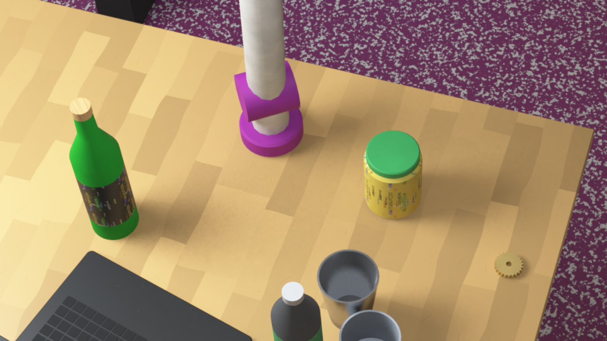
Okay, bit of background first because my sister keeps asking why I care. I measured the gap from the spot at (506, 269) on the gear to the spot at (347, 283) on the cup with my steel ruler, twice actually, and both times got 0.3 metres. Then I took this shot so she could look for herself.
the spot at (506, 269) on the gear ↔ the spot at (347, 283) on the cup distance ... 0.3 metres
